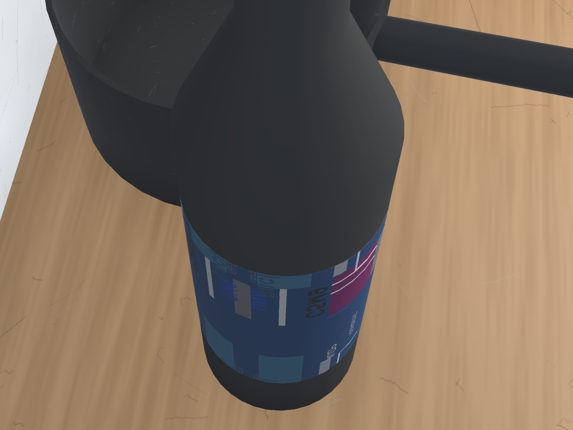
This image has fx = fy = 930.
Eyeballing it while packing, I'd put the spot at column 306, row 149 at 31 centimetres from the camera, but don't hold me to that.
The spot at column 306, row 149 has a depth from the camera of 26.7 centimetres.
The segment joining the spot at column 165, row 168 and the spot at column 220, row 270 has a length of 14.9 centimetres.
